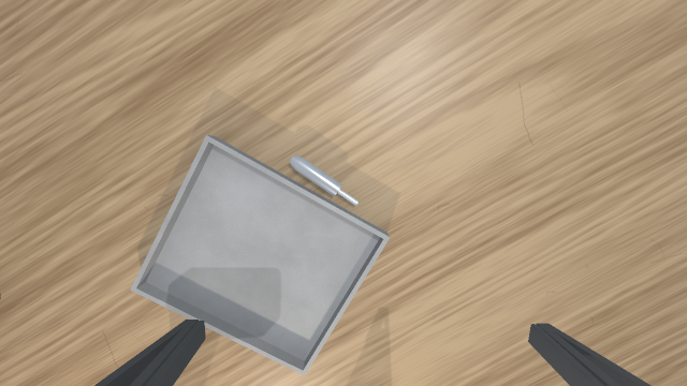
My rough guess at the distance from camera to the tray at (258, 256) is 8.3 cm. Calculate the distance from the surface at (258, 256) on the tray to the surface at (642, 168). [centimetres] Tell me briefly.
Around 30.8 centimeters.
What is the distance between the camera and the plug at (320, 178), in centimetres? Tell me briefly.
19.3 centimeters.
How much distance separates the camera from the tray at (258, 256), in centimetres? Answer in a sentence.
It's roughly 20.9 centimeters from the lens.
